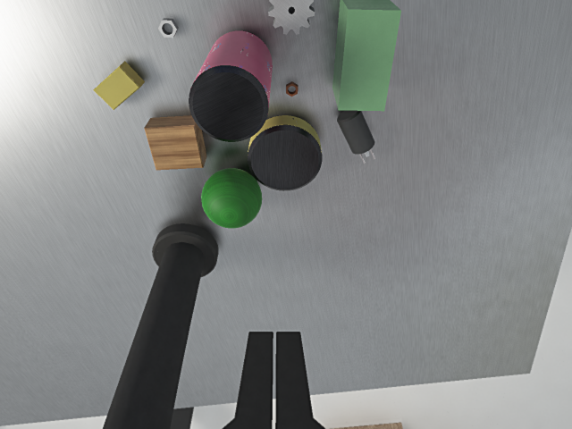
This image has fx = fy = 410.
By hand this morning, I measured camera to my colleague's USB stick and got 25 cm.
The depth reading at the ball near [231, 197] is 46 cm.
